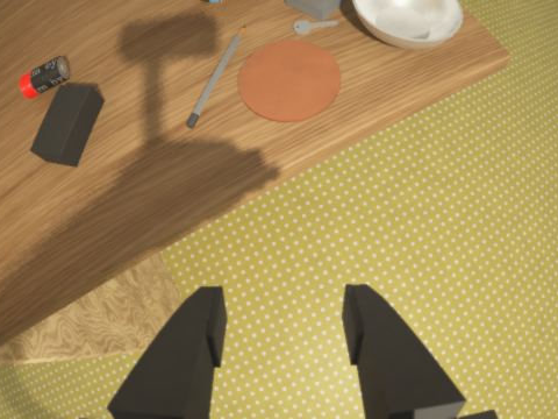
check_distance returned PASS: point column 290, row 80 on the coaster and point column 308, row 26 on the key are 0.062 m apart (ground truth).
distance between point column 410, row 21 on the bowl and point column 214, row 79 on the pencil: 0.176 m
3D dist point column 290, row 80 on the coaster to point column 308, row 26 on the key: 0.062 m
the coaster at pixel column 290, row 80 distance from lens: 0.264 m
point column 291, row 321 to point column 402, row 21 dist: 0.757 m
